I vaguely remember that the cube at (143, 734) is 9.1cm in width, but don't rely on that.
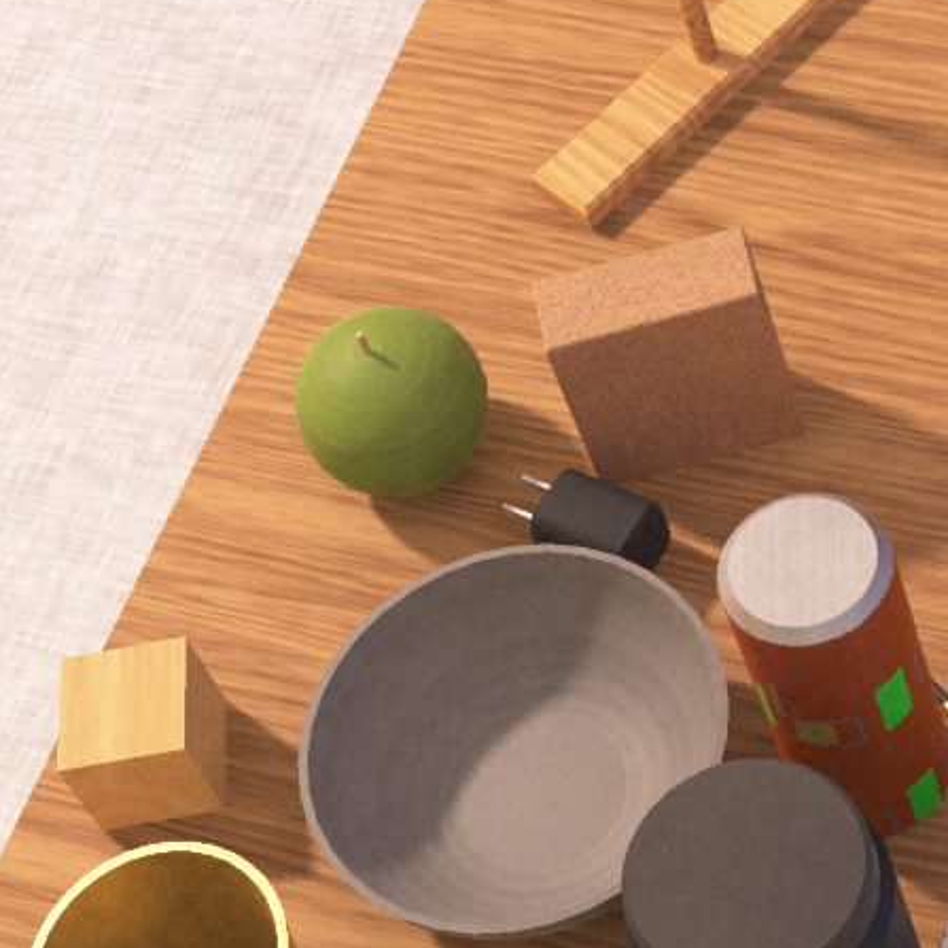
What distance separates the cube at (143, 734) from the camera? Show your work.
Physical span ≈ 5.8 cm
Endpoints: (58, 748), (225, 719)
Apparent span = sqrt((225 - 58)^2 + (748 - 719)^2) = 169 px
Focal length ≈ 3470 px
Distance = focal length * physical span / apparent span = 3470 * 5.8 / 169 = 119.1 cm
